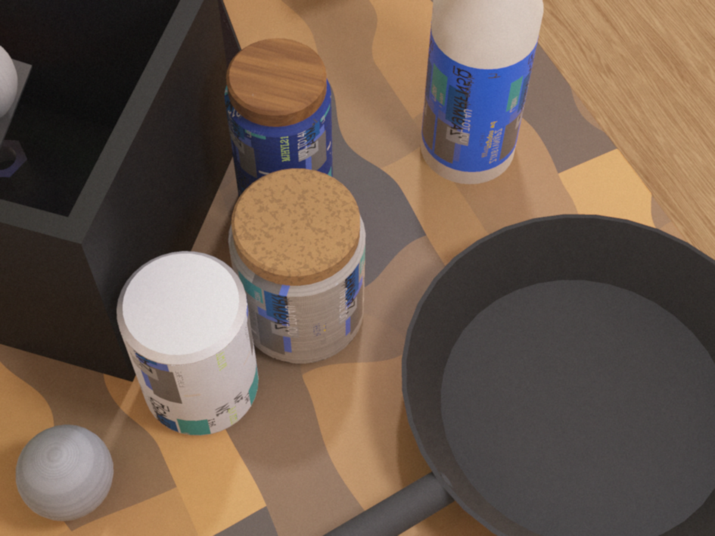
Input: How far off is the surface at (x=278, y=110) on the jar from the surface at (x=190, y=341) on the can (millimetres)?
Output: About 153mm
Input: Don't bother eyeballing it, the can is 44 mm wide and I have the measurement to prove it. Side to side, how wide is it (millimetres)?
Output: 44mm
